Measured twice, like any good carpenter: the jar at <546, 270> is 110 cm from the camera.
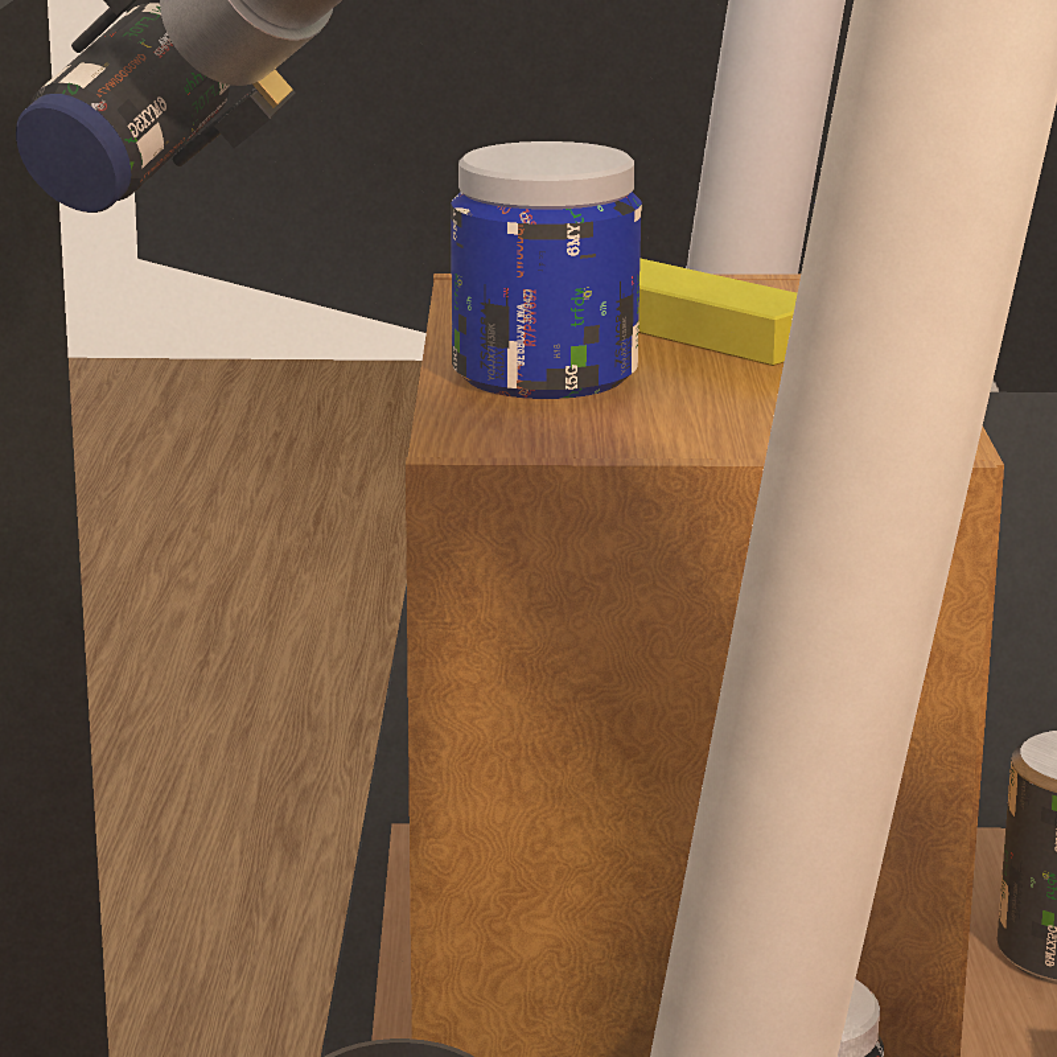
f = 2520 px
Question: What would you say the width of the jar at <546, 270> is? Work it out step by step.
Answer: Distance from the camera = 110.0 cm (given)
Endpoints: (452, 270), (638, 270)
Span in the image = 638 - 452 = 186 px
Actual span = distance from the camera * span in the image / focal length = 110.0 * 186 / 2520 = 8.1 cm
